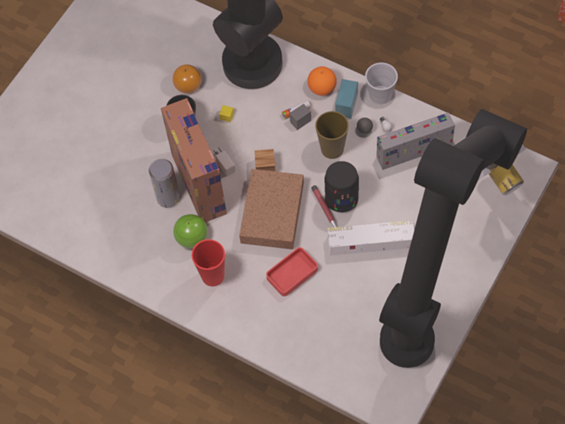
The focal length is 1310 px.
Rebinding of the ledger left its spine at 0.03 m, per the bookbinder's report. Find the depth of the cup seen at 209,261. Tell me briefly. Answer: The depth of the cup seen at 209,261 is 2.79 m.
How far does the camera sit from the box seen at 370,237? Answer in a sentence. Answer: The box seen at 370,237 has a depth from the camera of 2.78 m.
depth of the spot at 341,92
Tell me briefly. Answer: The depth of the spot at 341,92 is 2.94 m.
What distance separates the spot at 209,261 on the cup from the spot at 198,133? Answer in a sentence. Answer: Between the spot at 209,261 on the cup and the spot at 198,133, the distance is 0.28 m.
